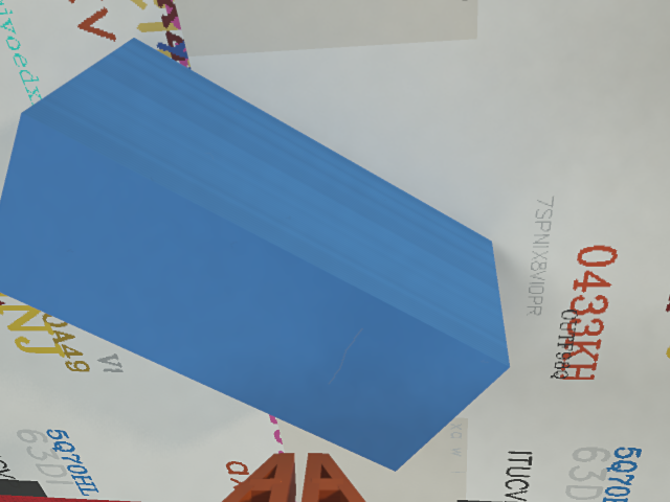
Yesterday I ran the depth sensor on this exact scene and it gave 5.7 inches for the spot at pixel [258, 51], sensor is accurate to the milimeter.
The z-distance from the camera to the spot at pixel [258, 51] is 5.7 inches.
